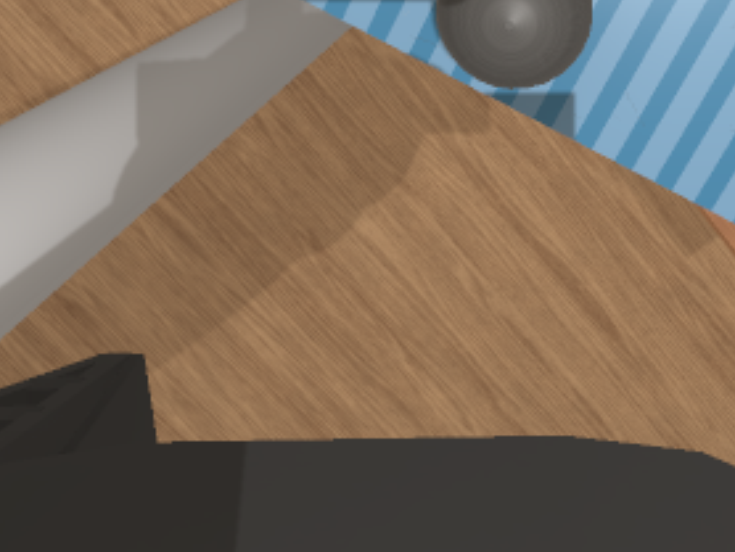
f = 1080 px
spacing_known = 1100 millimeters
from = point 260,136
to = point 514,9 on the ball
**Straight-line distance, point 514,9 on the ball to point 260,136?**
1100 millimeters.

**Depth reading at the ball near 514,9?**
348 millimeters.

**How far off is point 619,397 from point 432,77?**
514 millimeters.

